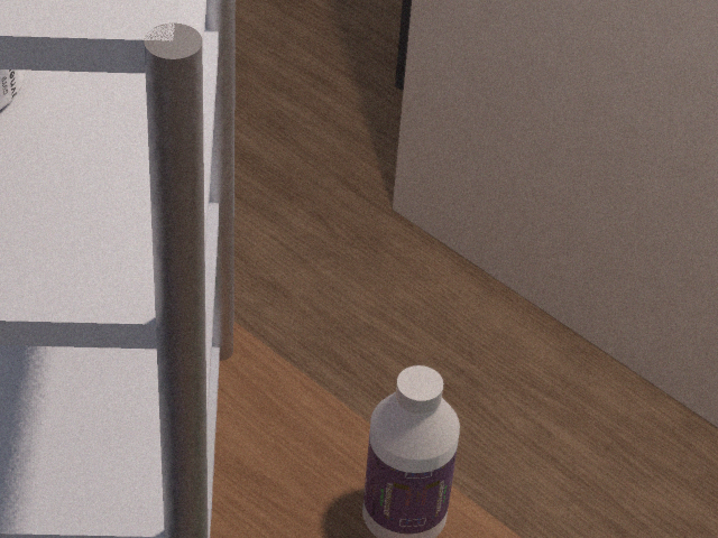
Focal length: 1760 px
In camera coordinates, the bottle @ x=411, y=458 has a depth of 1141 mm.
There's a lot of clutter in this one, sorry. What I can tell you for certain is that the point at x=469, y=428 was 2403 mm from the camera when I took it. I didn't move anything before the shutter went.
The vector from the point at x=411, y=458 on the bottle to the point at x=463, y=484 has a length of 1210 mm.
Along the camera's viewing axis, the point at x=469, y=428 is 2403 mm out.
